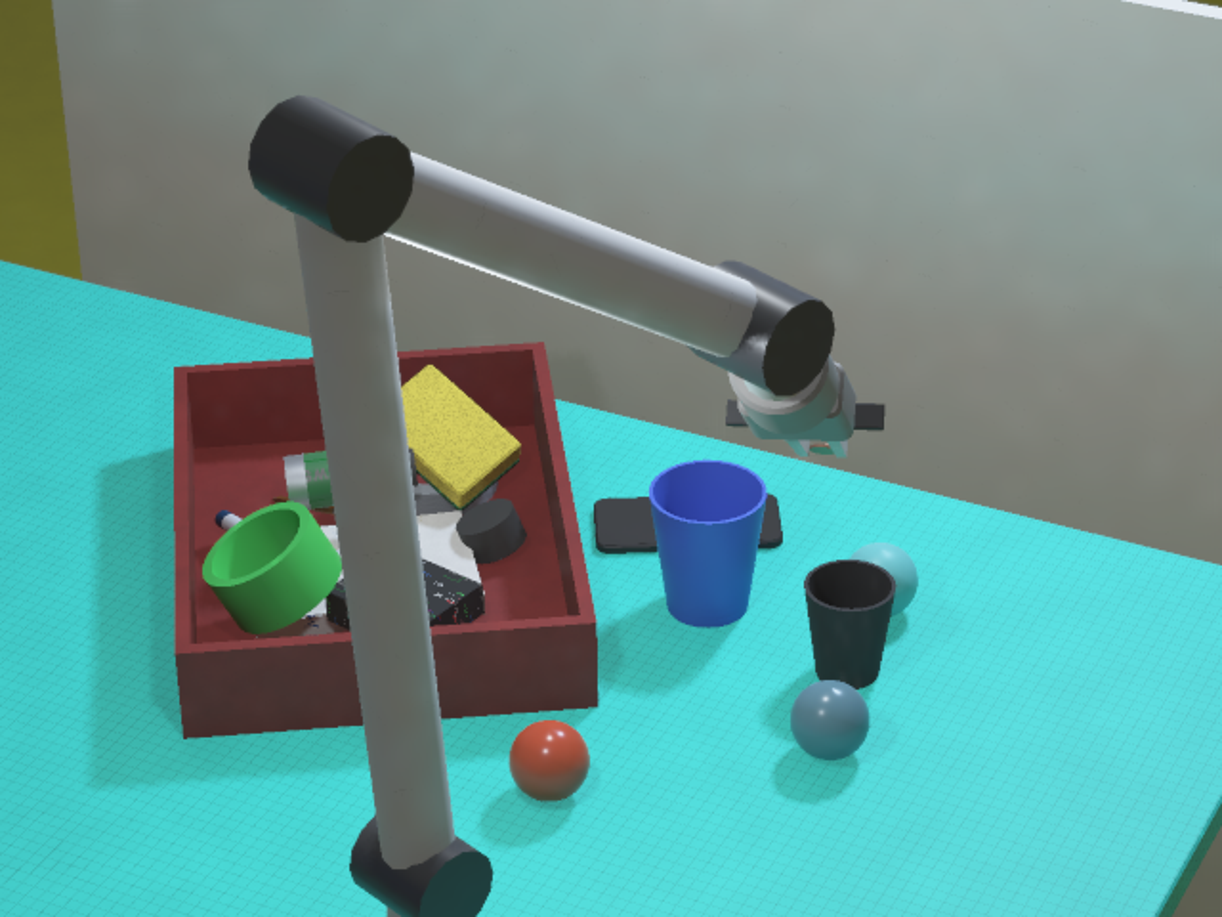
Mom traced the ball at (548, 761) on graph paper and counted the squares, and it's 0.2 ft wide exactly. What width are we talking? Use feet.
0.2 ft
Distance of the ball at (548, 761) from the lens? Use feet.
8.5 ft
